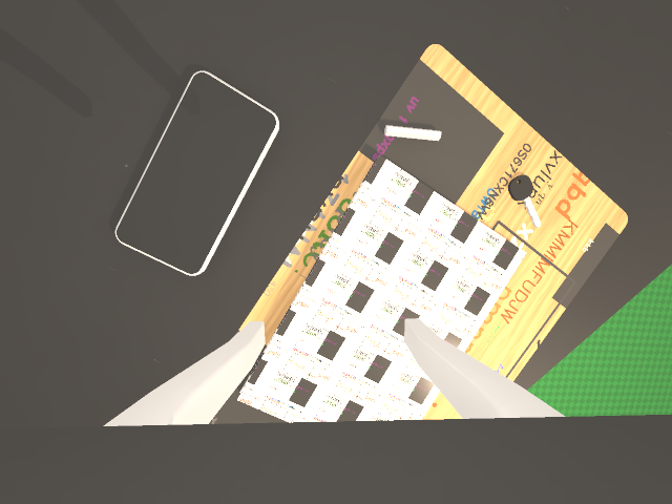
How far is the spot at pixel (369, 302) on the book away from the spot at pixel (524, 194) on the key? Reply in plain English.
Looks like 7.1 in.
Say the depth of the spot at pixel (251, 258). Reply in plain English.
Depth: 9 in.
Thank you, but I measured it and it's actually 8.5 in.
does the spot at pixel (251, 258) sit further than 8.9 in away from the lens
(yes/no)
no
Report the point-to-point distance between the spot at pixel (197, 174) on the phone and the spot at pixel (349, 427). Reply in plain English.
I get 8.2 in.
